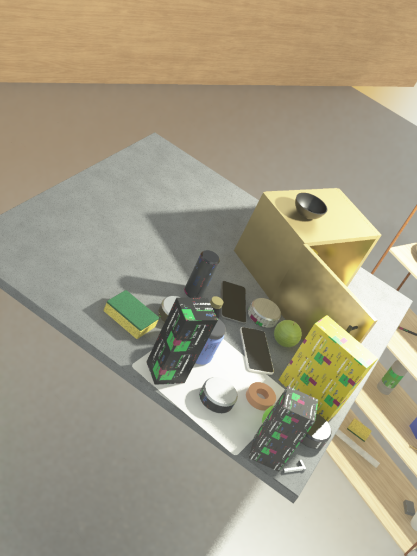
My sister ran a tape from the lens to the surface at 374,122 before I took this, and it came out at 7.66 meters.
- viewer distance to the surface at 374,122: 7.66 meters
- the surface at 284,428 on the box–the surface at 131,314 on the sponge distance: 0.64 meters
